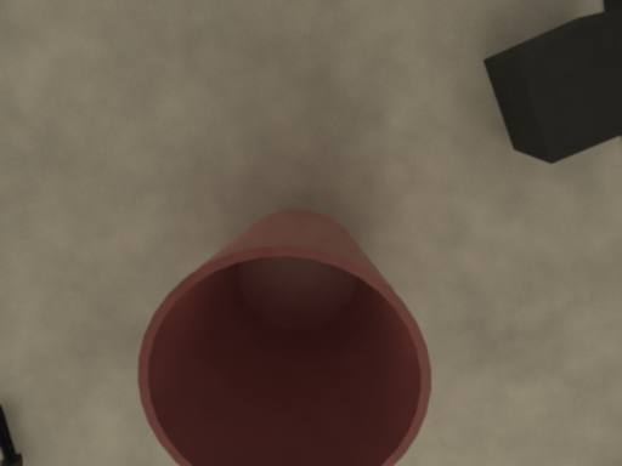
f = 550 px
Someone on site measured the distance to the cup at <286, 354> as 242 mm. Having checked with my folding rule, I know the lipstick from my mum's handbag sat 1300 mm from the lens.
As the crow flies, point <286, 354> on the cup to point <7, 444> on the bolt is 156 mm.
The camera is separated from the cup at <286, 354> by 242 mm.
